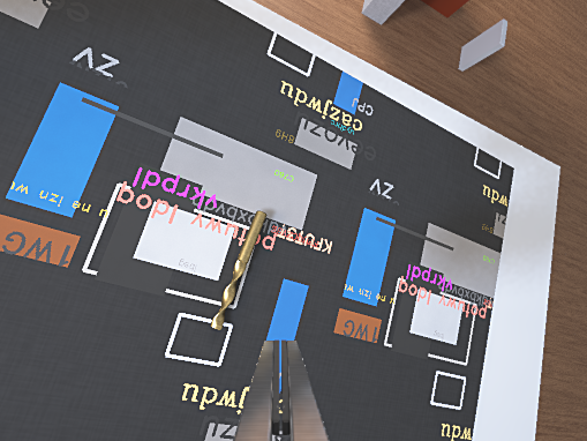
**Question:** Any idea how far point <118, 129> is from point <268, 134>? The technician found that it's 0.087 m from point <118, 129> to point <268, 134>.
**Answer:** 0.087 m

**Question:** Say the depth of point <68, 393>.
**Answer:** 0.149 m

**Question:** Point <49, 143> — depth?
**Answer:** 0.154 m

